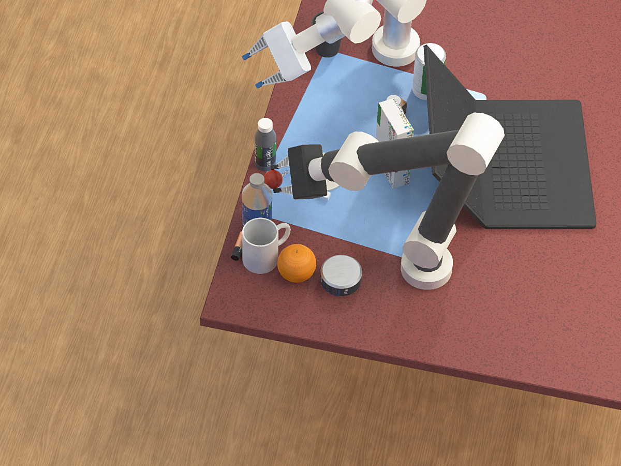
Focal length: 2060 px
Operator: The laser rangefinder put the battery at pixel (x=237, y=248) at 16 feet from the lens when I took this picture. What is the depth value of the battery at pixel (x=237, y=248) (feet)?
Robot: 16 feet
